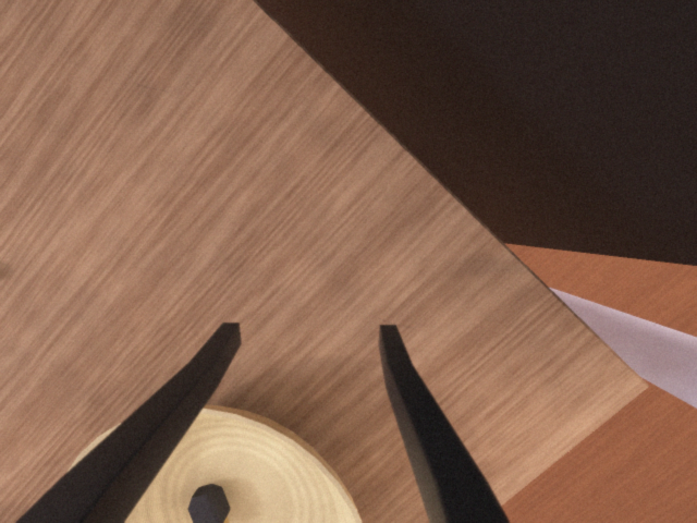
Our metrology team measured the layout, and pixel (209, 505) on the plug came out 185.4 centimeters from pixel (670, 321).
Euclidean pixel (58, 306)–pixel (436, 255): 36.4 centimeters.
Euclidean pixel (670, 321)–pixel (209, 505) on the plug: 185.4 centimeters.
